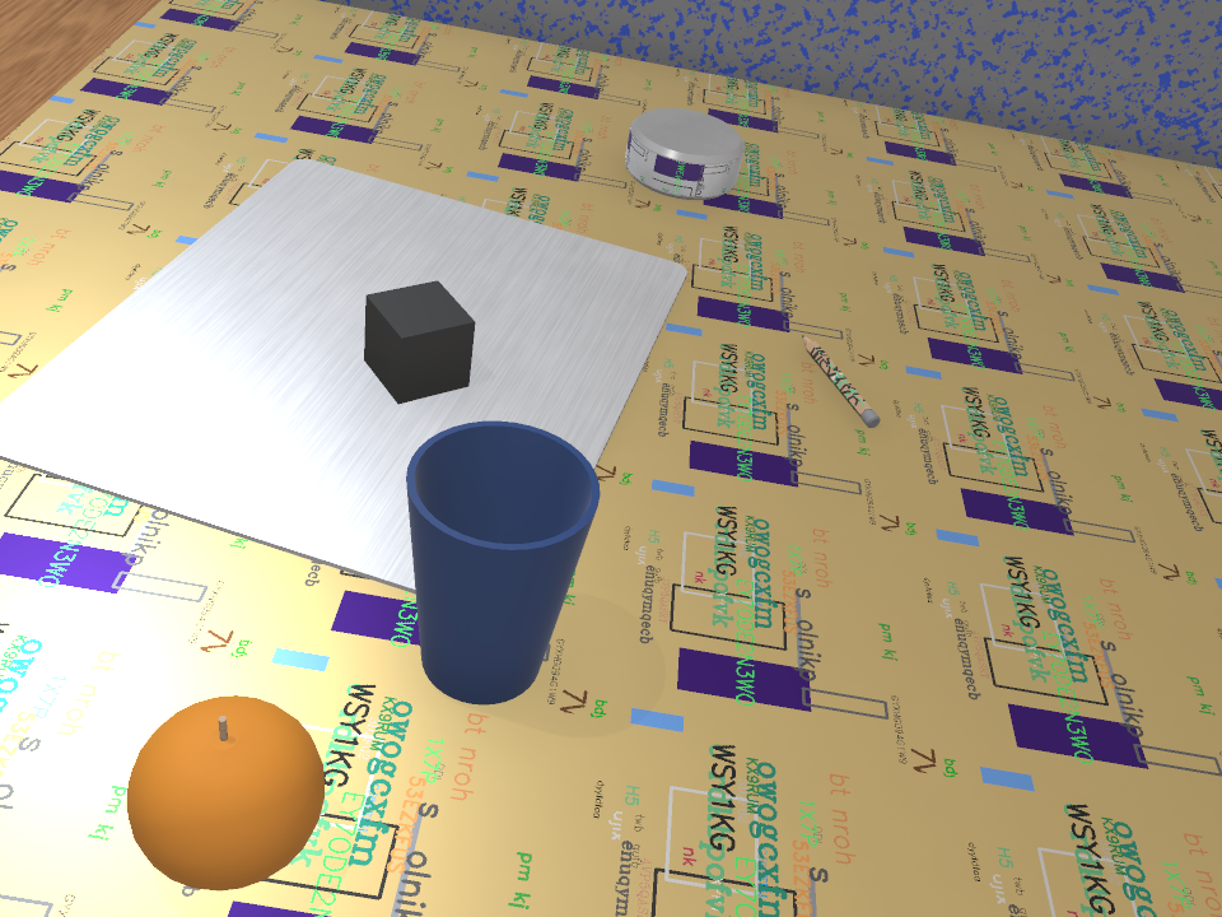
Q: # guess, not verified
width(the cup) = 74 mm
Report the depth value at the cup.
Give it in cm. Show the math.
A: Physical size ≈ 6.3 cm
Edges: (413, 569), (579, 555)
Apparent size = √((579 − 413)² + (569 − 555)²) = 167 px
Focal length ≈ 1200 px
Depth = focal length × physical size ÷ apparent size = 1200 × 6.3 ÷ 167 = 45.3 cm
